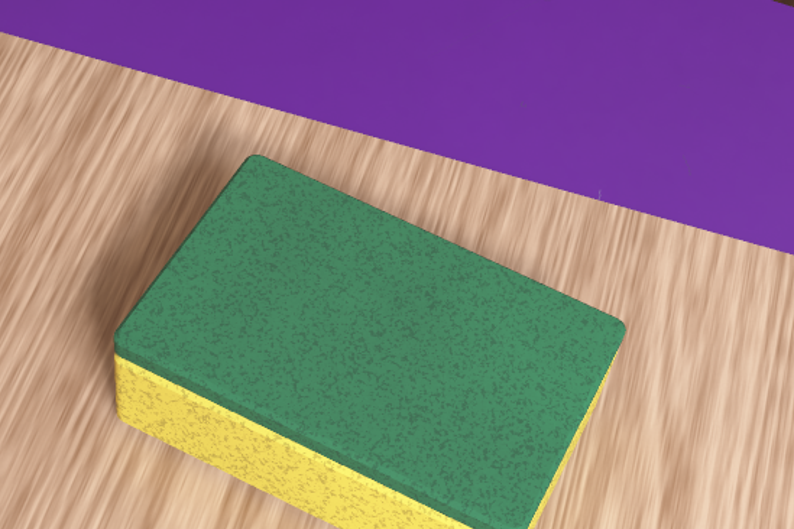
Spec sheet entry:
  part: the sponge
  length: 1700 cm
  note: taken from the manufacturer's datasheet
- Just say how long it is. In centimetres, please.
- I think there's been a mix-up: it looks like 9.2 cm, not 1700 cm.
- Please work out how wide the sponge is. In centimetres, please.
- 6.5 cm
